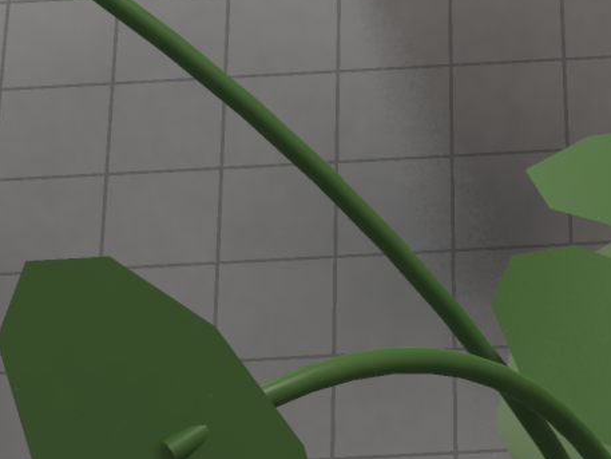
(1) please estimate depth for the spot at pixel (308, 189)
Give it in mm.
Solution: approximately 954mm
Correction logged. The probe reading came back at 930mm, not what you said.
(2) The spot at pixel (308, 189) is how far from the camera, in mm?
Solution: 930mm
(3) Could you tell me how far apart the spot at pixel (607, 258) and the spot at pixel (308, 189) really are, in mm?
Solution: approximately 372mm
